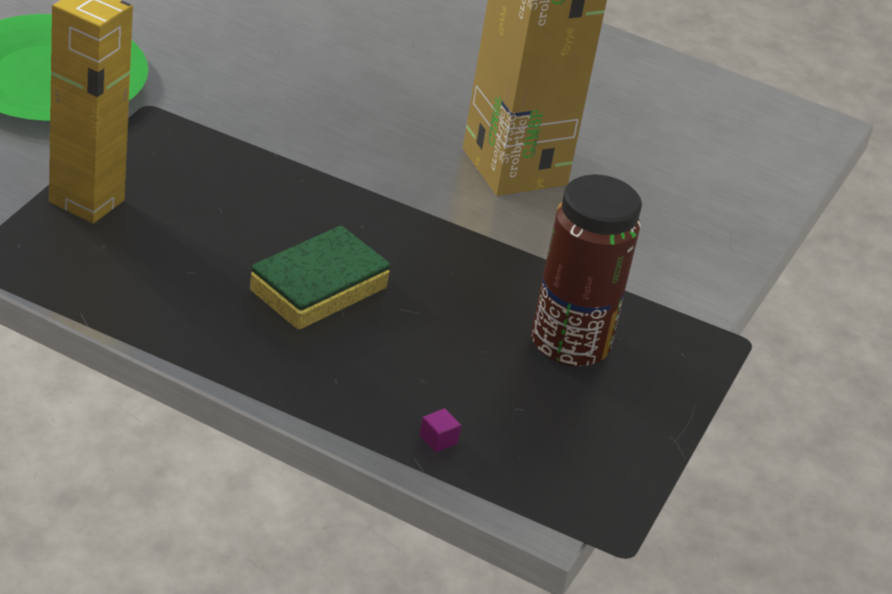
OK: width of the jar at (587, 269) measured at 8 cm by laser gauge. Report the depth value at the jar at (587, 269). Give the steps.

Real span: about 8.0 cm (given)
Opposite edges: (545, 261), (627, 279)
Span in the image = sqrt((627 - 545)^2 + (279 - 261)^2) = 84 px
Focal length: about 1960 px
Depth = focal length * real span / span in the image = 1960 * 8.0 / 84 = 186.7 cm
